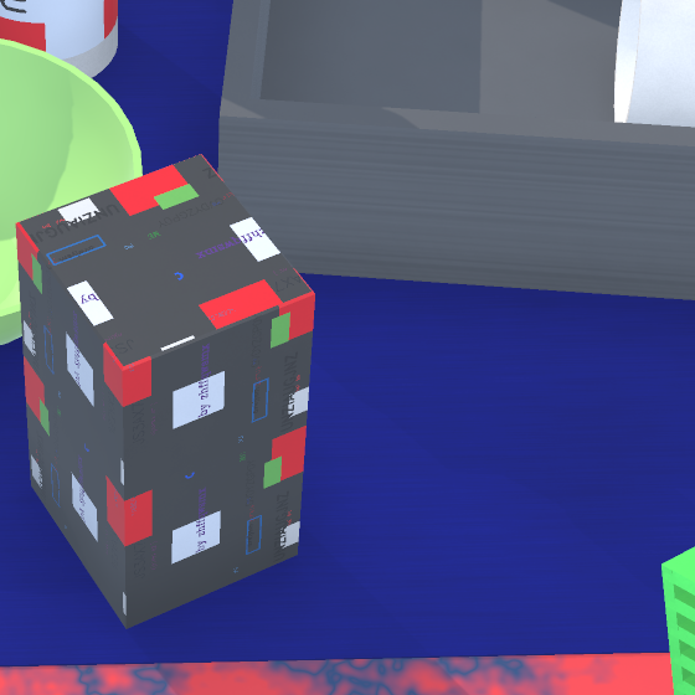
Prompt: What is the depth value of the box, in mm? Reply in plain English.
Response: Somewhere near 747 millimetres.

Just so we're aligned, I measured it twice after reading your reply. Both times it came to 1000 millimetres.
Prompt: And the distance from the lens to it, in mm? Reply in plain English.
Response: The depth is 1000 millimetres.

